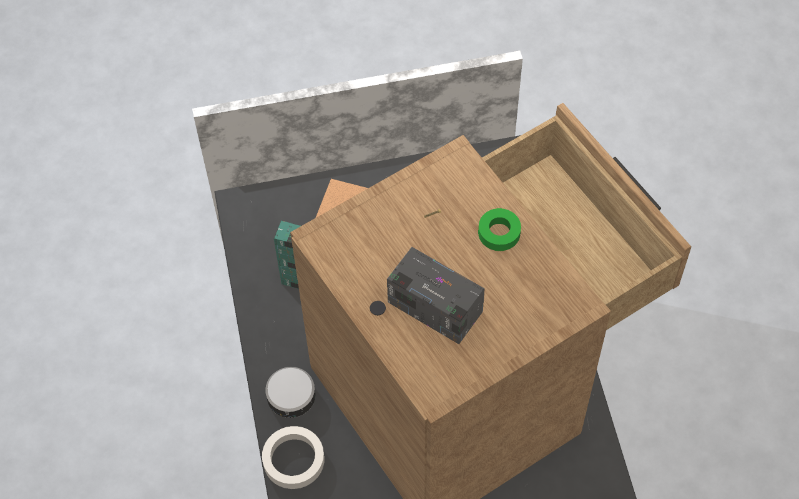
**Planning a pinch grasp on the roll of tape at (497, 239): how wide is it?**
0.06 m

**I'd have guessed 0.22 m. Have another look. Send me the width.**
0.06 m

